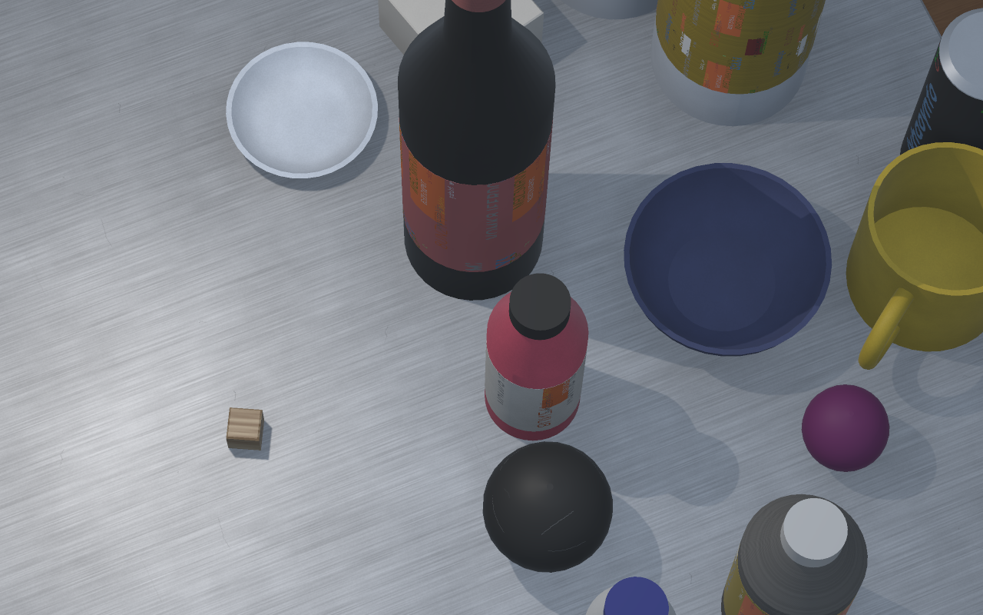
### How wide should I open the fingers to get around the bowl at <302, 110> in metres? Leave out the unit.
0.08

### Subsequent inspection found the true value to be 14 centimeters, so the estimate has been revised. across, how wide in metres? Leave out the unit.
0.14

